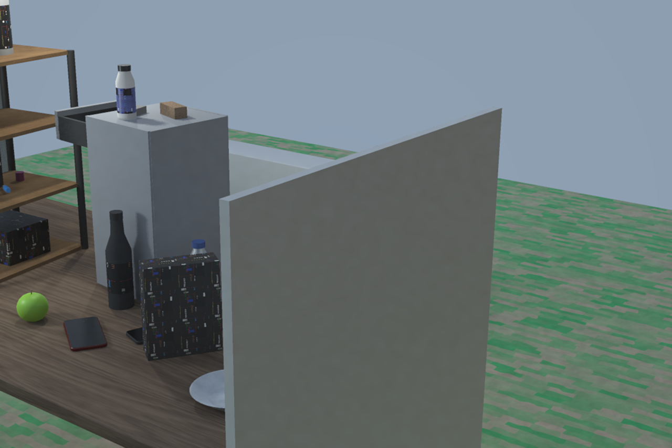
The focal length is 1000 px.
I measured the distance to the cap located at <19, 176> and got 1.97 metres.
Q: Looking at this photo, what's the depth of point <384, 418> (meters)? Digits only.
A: 1.47
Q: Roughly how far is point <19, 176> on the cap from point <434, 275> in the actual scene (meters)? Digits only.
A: 0.92
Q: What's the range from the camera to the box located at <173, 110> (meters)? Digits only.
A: 1.72
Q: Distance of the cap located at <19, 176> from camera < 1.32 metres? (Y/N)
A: N
